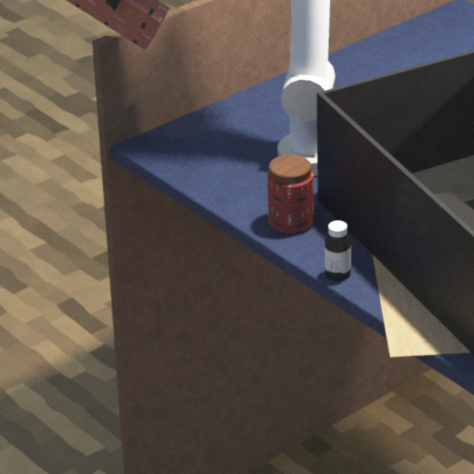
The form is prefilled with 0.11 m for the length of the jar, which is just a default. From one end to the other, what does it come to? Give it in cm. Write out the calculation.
Distance from the camera: about 359.4 cm
Opposite edges: (290, 155), (290, 233)
Size in pixels = 233 - 155 = 78 px
Focal length: about 2090 px
Real size = distance from the camera * size in pixels / focal length = 359.4 * 78 / 2090 = 13.4 cm
